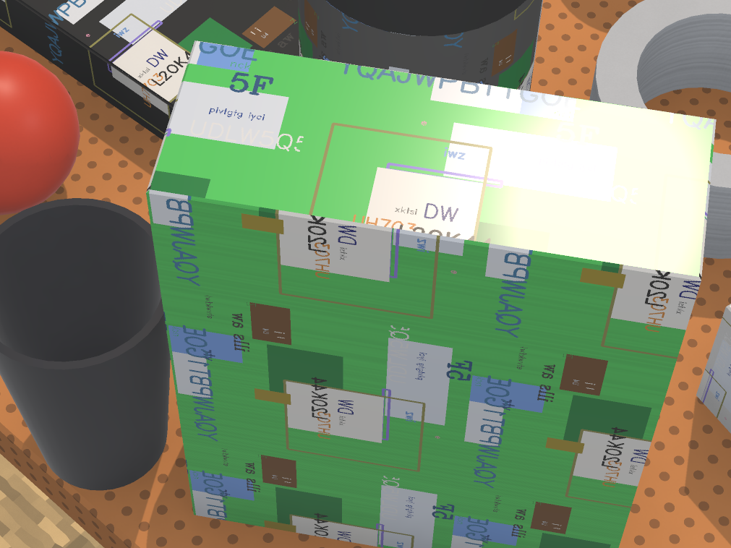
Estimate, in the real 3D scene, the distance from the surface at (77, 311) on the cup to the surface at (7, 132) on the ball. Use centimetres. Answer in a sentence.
The distance from the surface at (77, 311) on the cup to the surface at (7, 132) on the ball is 8.3 cm.
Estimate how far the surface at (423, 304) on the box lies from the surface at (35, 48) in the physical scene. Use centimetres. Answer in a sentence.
A string stretched from the surface at (423, 304) on the box to the surface at (35, 48) would measure 33.5 cm.
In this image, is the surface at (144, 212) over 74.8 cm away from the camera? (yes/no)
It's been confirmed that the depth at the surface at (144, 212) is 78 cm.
yes
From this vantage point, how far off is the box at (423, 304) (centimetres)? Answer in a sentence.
The distance from the camera to the box at (423, 304) is 54.1 cm.
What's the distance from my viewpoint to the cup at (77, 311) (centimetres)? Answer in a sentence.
The camera sees the cup at (77, 311) at a depth of 68.9 cm.
